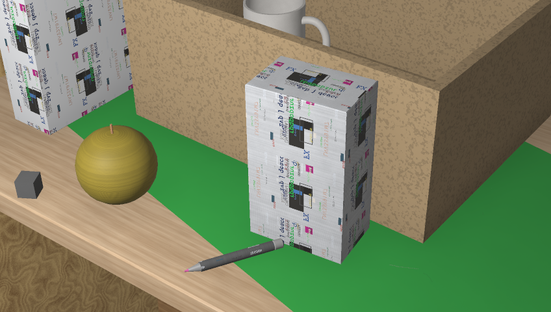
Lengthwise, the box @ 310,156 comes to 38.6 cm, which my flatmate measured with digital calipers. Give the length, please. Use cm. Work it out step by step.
Actual size = 38.6 cm (your figure)
No estimate is needed, so the answer is 38.6 cm.
